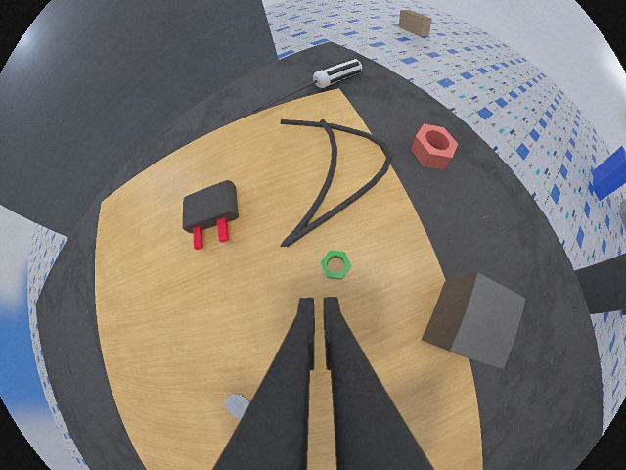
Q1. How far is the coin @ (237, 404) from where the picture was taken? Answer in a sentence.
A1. The camera is 0.111 m from the coin @ (237, 404).

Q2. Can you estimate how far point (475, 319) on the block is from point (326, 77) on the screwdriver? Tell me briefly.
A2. About 0.225 m.

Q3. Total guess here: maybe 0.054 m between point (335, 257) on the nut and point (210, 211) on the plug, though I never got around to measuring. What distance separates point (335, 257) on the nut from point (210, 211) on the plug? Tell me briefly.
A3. 0.092 m or so.

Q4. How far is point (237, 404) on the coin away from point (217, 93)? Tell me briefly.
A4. Estimated: 0.32 m.

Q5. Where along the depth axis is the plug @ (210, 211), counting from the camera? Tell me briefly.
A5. 0.142 m.

